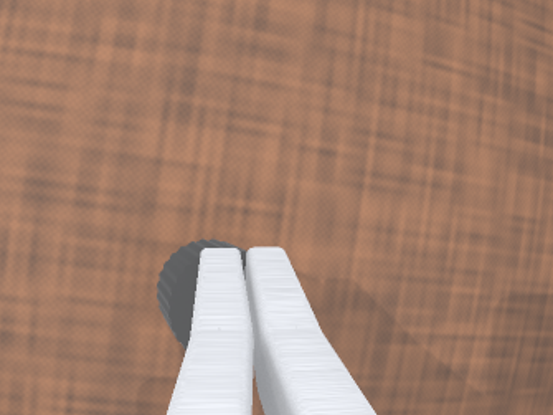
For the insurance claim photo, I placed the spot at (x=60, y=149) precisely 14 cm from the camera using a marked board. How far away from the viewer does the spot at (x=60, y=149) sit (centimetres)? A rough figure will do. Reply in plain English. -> Relative to the camera, the spot at (x=60, y=149) sits at a depth of 14 cm.
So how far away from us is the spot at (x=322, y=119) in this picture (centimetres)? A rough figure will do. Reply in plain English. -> The distance between the lens and the spot at (x=322, y=119) is 16 cm.
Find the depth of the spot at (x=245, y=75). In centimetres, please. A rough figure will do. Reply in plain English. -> The camera is separated from the spot at (x=245, y=75) by 15 cm.
